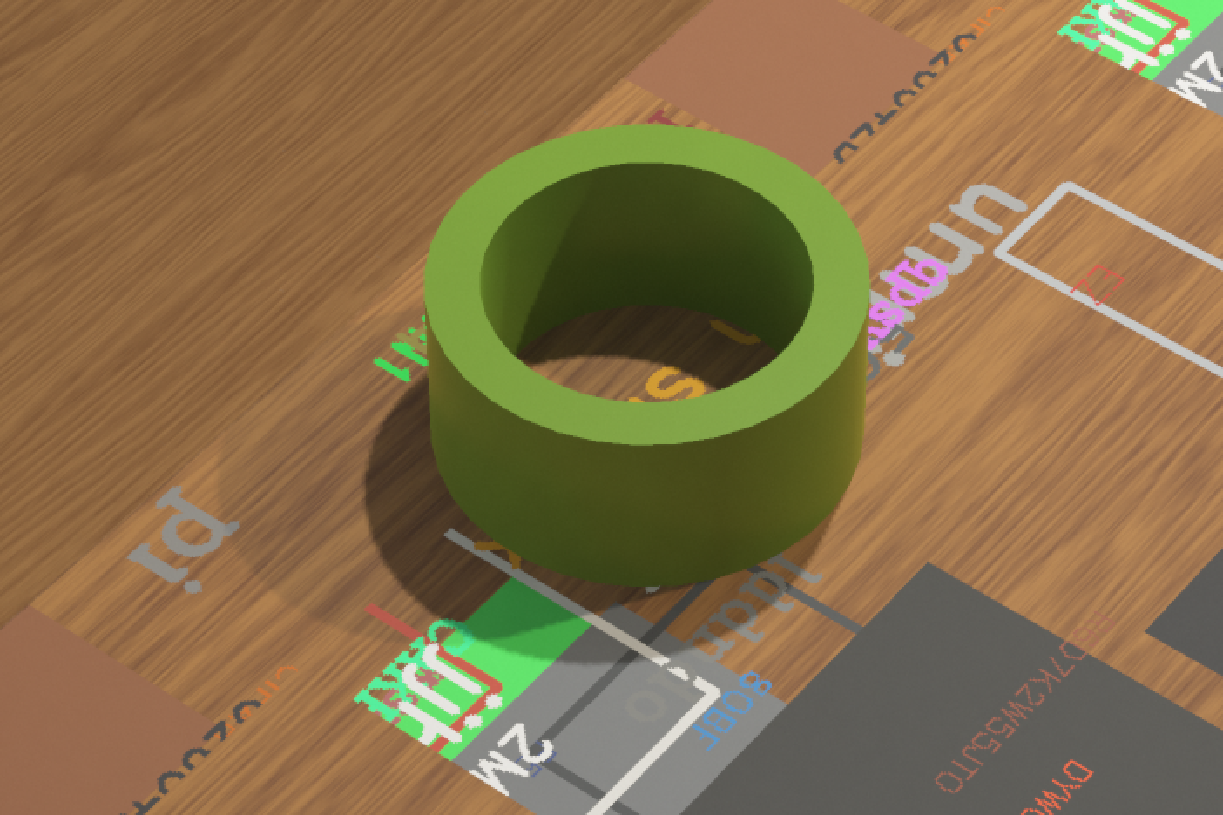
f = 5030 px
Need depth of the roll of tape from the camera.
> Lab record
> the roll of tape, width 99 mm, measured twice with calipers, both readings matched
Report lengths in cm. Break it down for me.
True span = 9.9 cm (your figure)
Endpoints: (427, 355), (866, 355)
Apparent span = 866 - 427 = 439 px
Depth = focal length * true span / apparent span = 5030 * 9.9 / 439 = 113.4 cm
